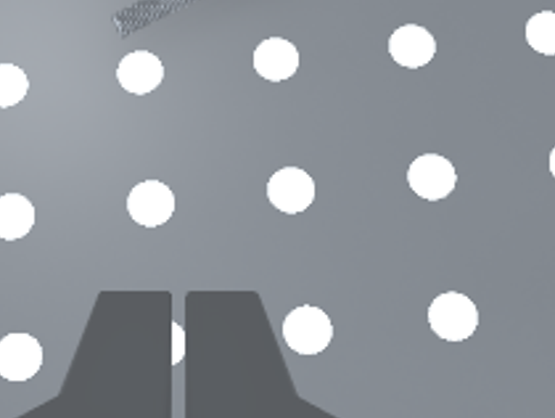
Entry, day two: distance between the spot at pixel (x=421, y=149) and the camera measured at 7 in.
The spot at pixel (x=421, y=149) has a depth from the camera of 7 in.
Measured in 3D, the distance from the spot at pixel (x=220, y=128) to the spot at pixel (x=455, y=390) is 2 in.
